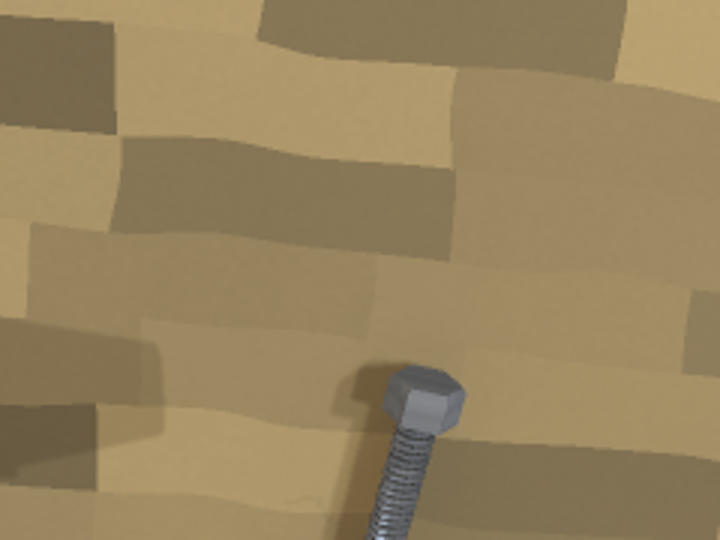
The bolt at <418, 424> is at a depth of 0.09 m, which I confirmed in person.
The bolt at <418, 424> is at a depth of 0.09 m.
